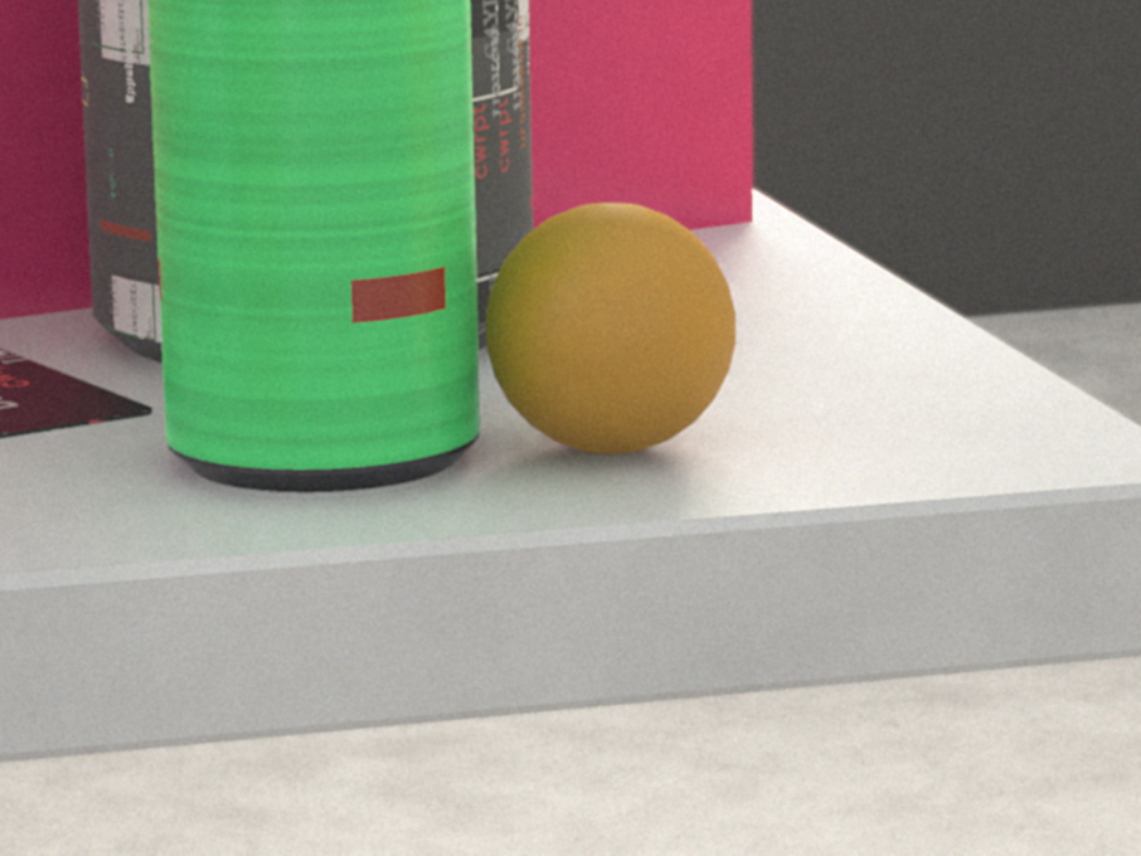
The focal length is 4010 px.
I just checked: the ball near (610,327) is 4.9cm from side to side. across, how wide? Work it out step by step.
Actual size = 4.9 cm (as stated)
So the width is 4.9 cm.
